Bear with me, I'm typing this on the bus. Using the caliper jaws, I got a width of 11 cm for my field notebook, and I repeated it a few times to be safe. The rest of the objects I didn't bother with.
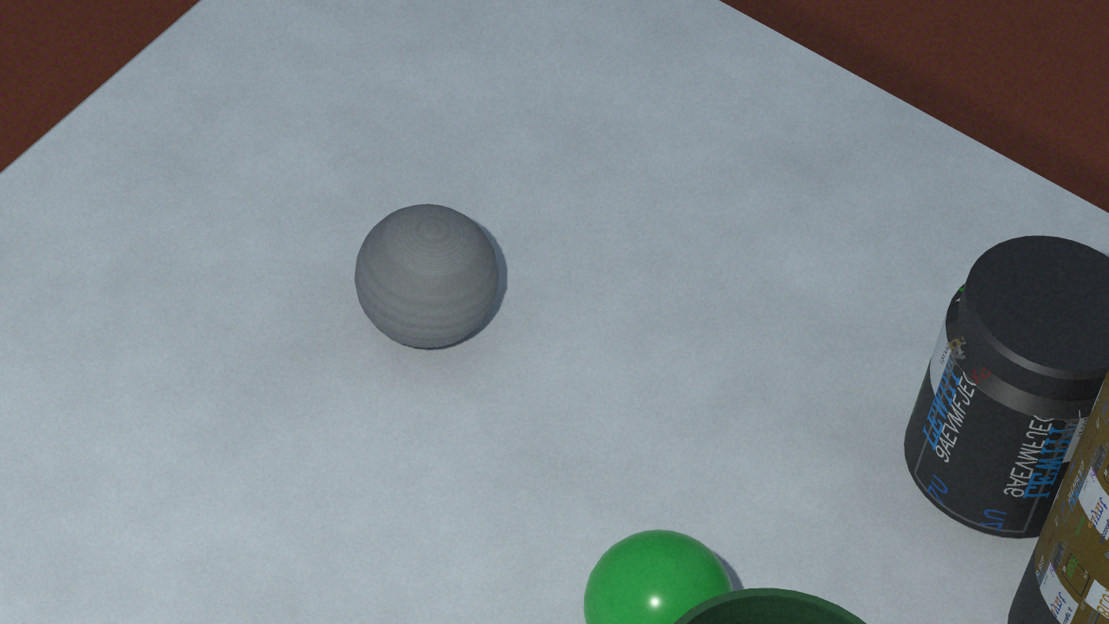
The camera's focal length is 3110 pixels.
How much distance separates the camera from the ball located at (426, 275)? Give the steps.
True span ~ 5.1 cm
Edges: (362, 243), (490, 308)
Span in pixels = sqrt((490 - 362)**2 + (308 - 243)**2) = 144 px
Depth = focal length * true span / span in pixels = 3110 * 5.1 / 144 = 110.1 cm
